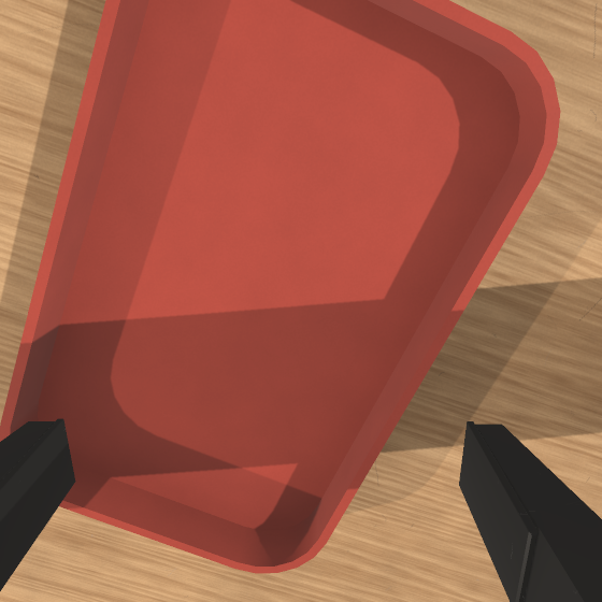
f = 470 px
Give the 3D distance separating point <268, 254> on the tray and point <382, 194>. around 5 cm
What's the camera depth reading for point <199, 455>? around 22.3 cm
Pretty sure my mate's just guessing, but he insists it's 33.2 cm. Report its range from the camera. around 22.3 cm
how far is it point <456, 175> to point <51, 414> around 20.4 cm
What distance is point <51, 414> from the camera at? around 21.8 cm
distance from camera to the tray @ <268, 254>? around 18.9 cm
